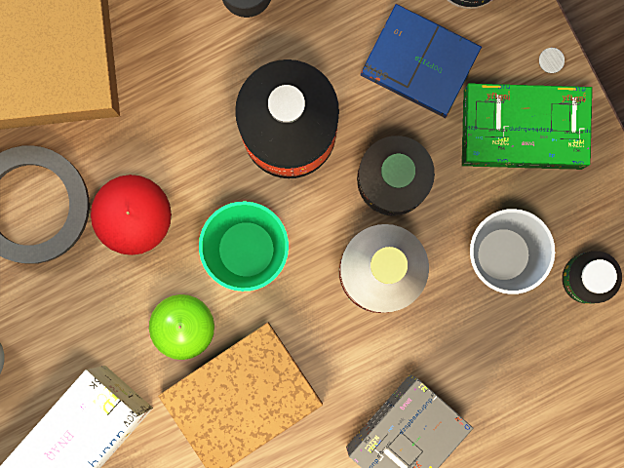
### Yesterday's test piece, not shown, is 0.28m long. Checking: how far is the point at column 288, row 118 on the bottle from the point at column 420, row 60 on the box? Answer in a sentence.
The distance is about 0.3m.

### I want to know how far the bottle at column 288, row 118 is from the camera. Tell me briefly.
2.1m from the camera.

